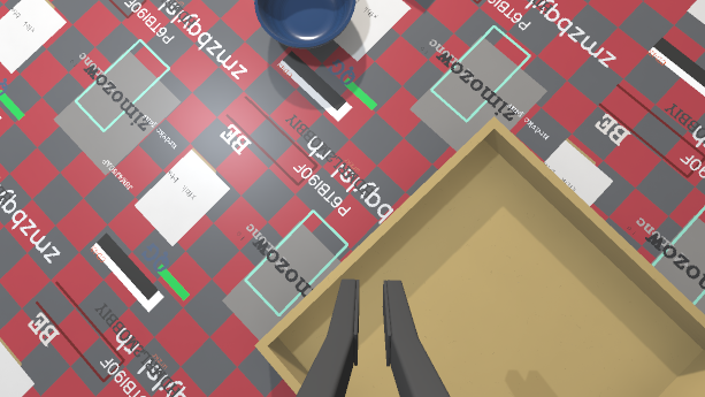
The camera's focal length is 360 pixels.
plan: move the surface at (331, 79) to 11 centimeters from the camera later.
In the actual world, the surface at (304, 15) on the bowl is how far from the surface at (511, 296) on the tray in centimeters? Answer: 31.2 centimeters.
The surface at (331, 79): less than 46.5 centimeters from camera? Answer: Yes.
